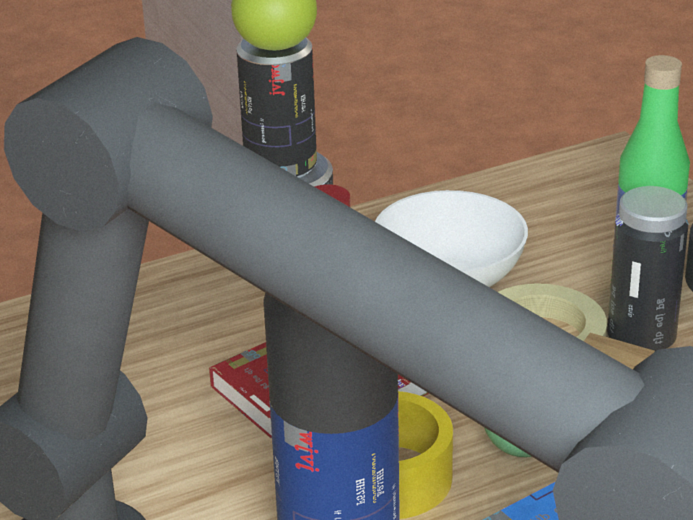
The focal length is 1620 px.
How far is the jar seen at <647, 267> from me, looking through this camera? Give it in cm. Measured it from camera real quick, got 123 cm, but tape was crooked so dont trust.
134.1
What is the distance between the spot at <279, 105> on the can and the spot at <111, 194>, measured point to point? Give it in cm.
52.3
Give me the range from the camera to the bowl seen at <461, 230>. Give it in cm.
153.7
